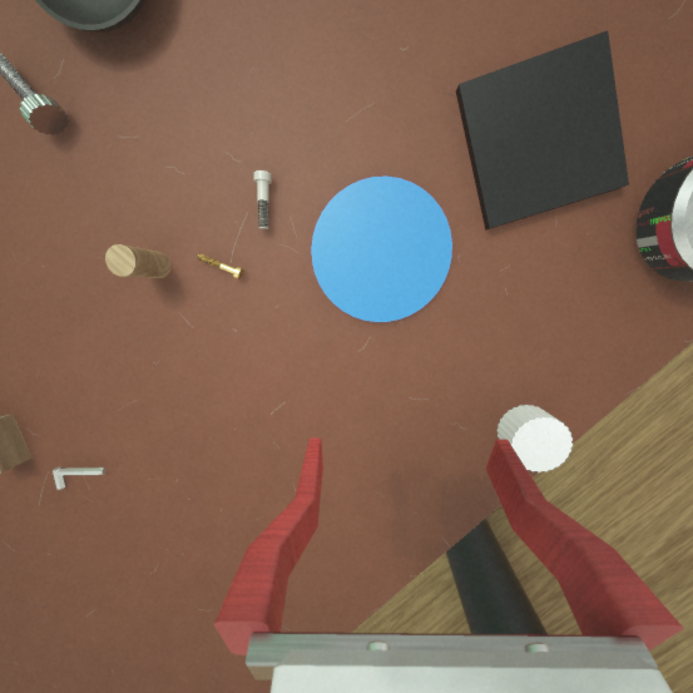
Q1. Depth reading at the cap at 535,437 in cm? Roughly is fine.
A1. 23

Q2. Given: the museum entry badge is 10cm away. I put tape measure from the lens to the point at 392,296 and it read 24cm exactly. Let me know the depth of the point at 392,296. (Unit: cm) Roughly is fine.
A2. 24

